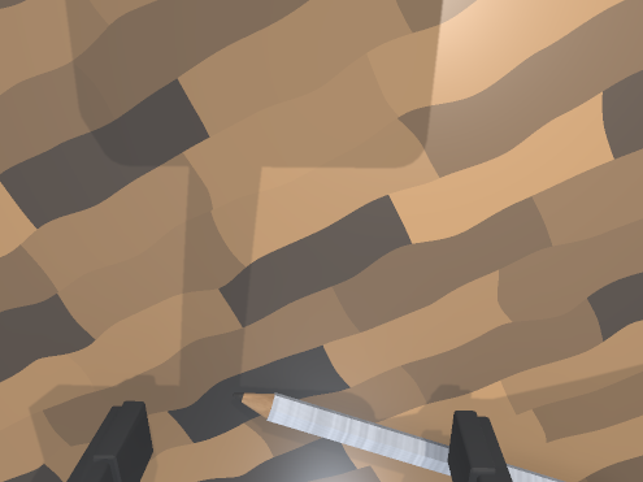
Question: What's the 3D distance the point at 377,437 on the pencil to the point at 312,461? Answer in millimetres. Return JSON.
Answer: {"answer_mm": 26}

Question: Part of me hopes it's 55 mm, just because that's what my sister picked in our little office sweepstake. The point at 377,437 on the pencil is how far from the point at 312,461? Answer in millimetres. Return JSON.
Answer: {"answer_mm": 26}

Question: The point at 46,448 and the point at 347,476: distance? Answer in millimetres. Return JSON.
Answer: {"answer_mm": 94}

